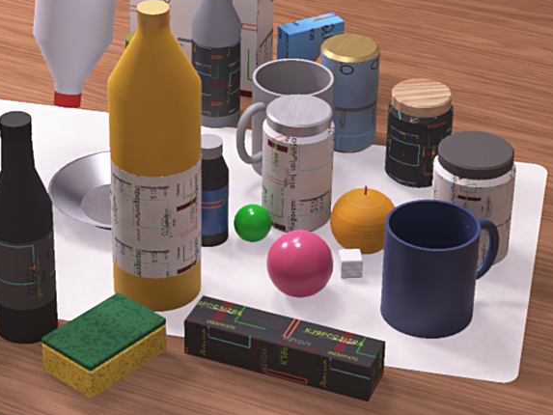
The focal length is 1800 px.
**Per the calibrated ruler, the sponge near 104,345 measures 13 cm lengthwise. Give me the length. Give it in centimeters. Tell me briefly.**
13 cm end to end.

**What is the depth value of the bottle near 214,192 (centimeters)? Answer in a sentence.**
That's 213 cm.

